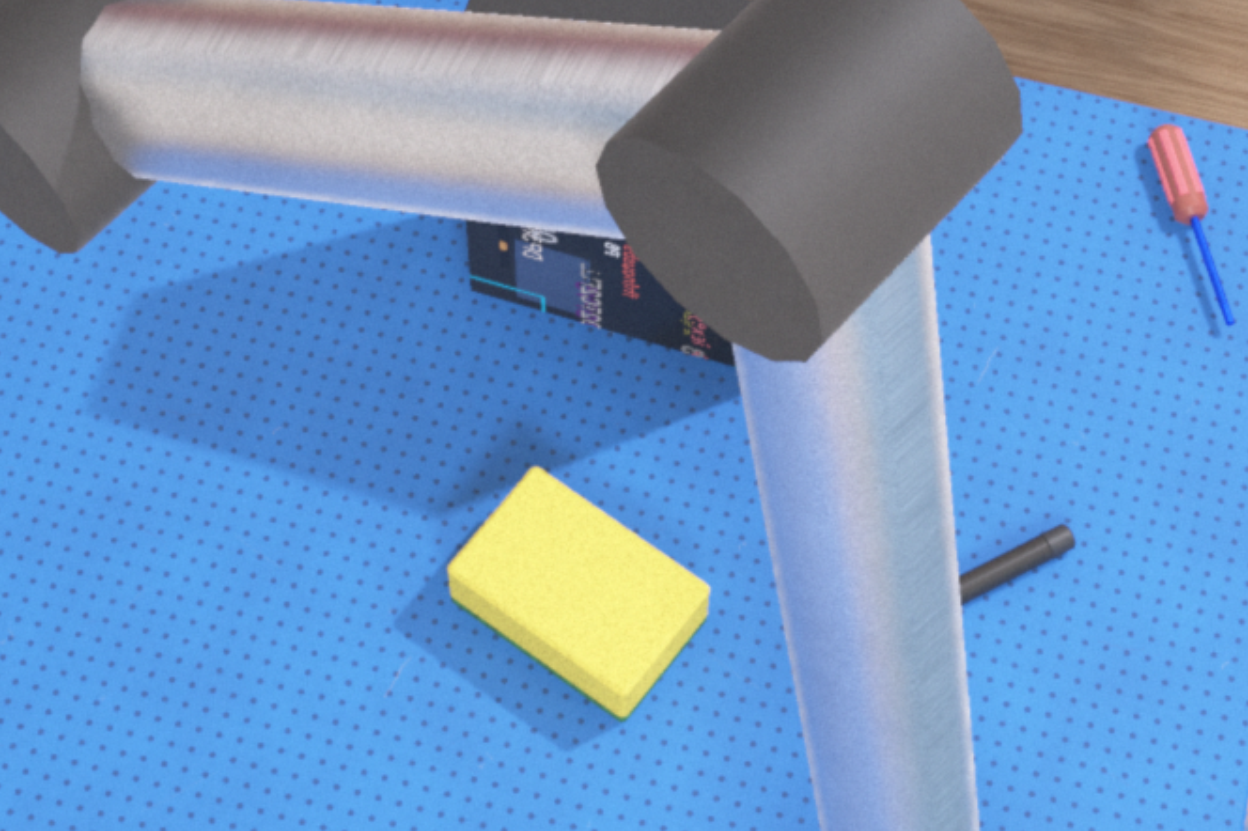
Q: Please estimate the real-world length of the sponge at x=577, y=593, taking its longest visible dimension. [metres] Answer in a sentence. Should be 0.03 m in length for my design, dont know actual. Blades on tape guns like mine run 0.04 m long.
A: I'd say 0.1 m.
